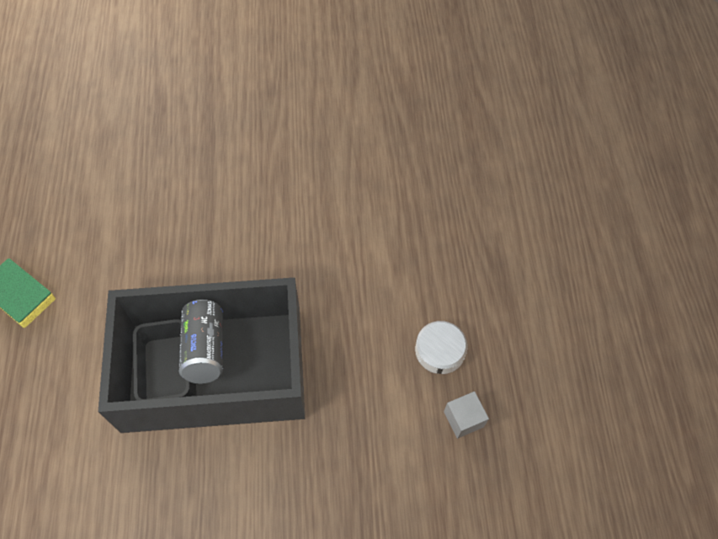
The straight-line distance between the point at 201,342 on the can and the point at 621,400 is 691 millimeters.
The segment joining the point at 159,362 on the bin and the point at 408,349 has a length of 424 millimeters.
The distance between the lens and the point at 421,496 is 1124 millimeters.
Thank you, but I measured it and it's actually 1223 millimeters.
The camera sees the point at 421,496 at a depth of 1223 millimeters.
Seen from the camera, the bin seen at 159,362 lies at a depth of 1321 millimeters.
